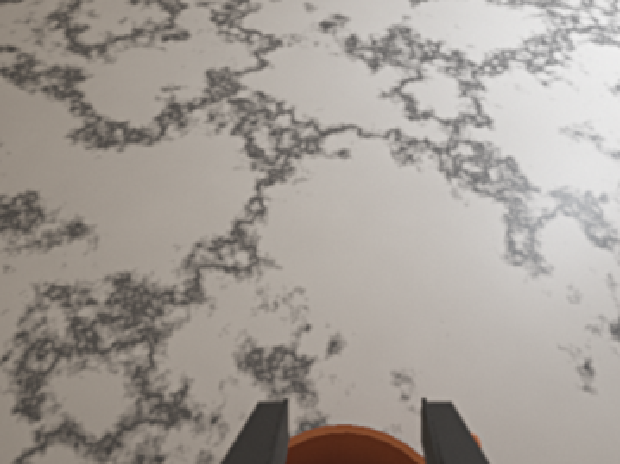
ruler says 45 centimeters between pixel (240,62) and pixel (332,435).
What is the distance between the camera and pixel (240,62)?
roughly 56.9 centimeters
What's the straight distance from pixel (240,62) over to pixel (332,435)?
45 centimeters
